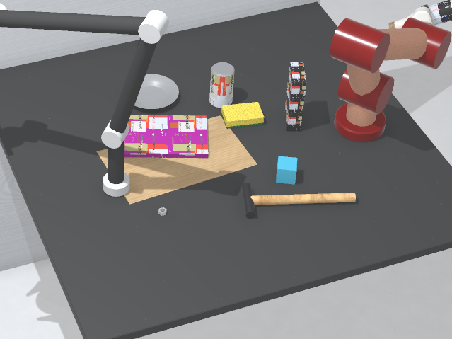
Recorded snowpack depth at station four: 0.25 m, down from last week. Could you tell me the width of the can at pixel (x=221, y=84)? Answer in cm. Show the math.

Distance from the camera ~ 330.4 cm
Opposite edges: (210, 84), (232, 85)
Apparent size = sqrt((232 - 210)**2 + (85 - 84)**2) = 22 px
Focal length ~ 1160 px
Real size = distance from the camera * apparent size / focal length = 330.4 * 22 / 1160 = 6.3 cm
